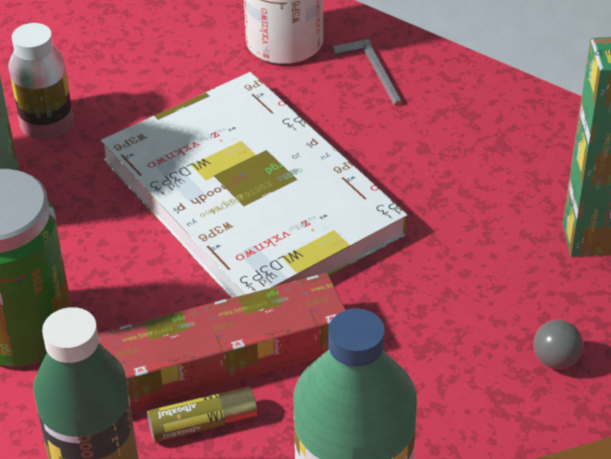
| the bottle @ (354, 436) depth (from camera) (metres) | 0.82 |
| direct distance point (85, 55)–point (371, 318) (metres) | 0.558 |
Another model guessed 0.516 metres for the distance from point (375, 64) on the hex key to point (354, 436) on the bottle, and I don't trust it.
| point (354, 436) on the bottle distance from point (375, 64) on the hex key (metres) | 0.506 |
